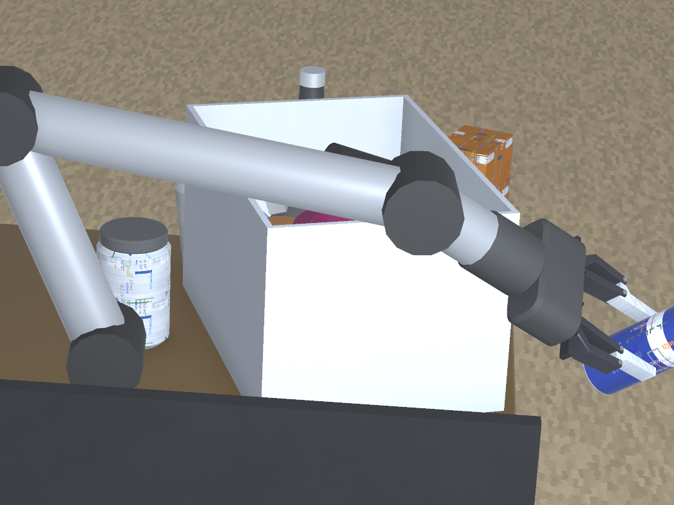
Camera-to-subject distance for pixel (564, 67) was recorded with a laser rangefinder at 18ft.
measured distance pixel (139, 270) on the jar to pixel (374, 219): 1.4ft
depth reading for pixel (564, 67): 18ft
